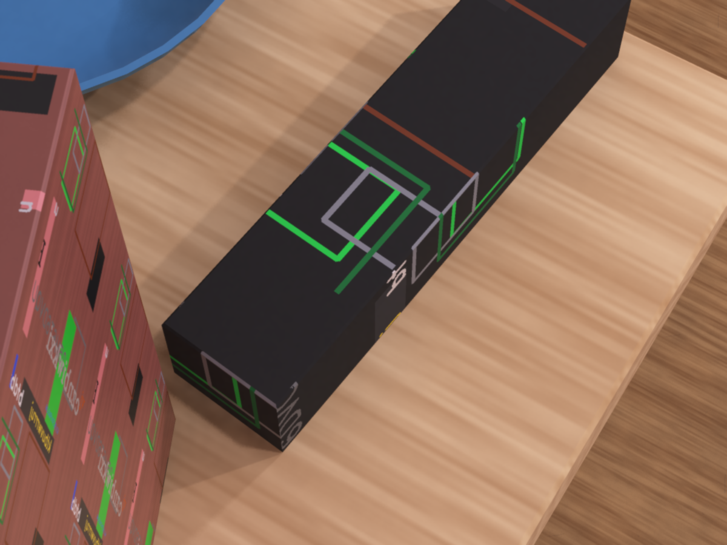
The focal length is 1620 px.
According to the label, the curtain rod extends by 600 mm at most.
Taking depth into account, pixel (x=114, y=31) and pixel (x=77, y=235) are 240 mm apart.
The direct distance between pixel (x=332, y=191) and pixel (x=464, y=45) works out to 72 mm.
